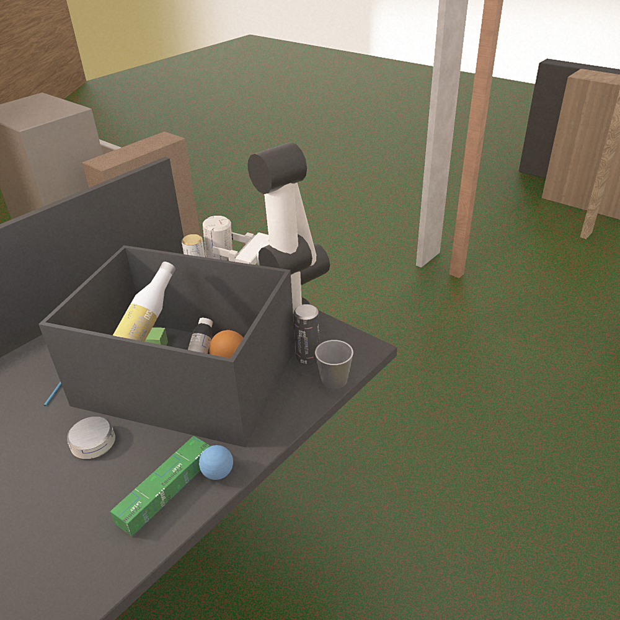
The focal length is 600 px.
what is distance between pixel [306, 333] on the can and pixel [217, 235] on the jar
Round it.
About 44 cm apart.
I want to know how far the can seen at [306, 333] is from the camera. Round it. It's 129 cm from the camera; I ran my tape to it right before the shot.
It's 129 cm away.
